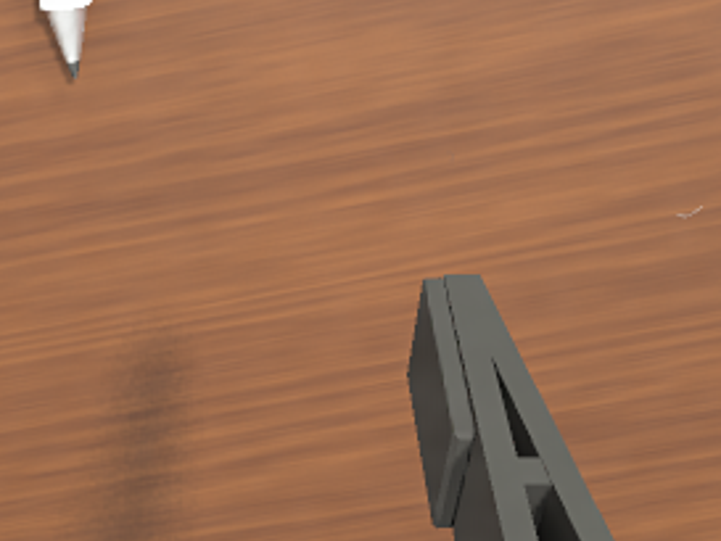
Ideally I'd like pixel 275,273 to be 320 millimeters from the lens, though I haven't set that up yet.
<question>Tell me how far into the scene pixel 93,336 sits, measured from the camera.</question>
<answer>~245 millimeters</answer>
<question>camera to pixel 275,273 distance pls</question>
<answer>~244 millimeters</answer>
